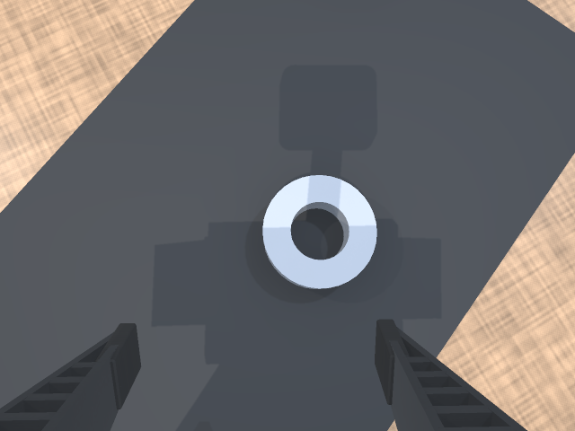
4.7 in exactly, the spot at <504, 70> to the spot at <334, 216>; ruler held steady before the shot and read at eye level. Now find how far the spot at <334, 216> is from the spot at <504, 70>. 4.7 in
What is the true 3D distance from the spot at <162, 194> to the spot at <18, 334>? Straight line: 3.5 in.
